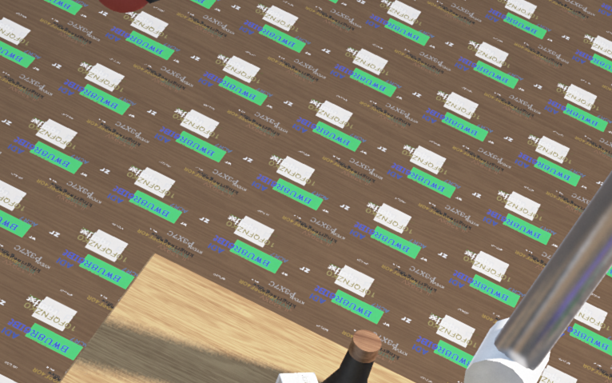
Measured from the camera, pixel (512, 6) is 477 centimeters away.
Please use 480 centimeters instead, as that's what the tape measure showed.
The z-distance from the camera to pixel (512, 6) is 480 centimeters.
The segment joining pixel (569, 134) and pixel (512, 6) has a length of 40 centimeters.
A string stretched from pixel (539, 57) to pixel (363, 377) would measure 246 centimeters.
